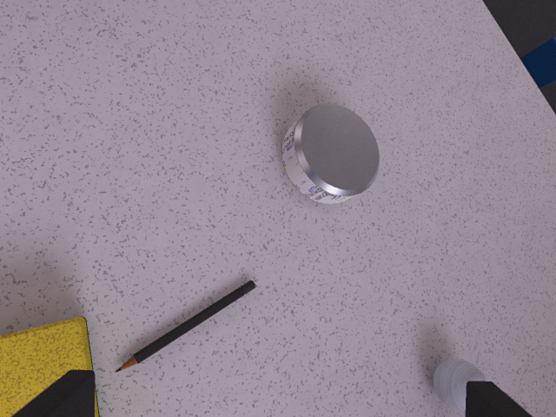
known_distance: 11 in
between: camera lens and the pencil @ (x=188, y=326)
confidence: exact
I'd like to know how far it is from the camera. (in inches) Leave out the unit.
11

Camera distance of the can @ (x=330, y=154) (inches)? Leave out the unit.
13

